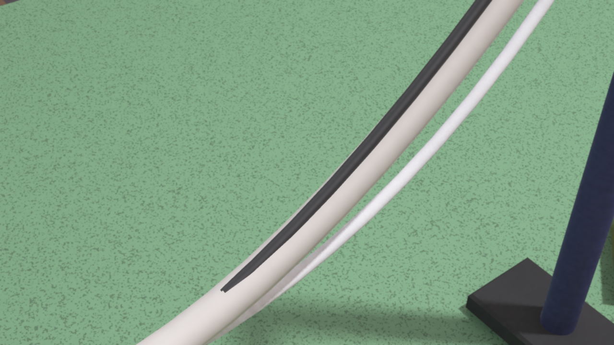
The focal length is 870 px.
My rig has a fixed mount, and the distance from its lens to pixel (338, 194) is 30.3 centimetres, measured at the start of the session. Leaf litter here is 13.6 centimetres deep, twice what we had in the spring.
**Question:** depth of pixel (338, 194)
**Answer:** 30.3 centimetres.

